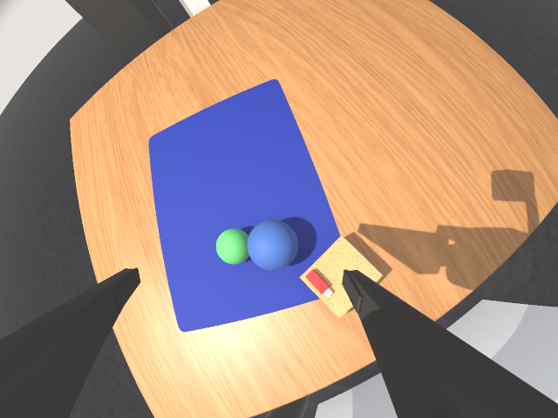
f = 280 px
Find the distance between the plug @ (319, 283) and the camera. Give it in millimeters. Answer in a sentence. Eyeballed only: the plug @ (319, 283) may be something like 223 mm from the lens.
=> I'd estimate 277 mm.
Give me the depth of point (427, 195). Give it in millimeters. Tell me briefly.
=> Estimated at 305 mm.
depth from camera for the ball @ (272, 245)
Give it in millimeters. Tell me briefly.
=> 277 mm from the camera.
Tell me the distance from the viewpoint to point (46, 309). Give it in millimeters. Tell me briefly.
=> Maybe 1435 mm.
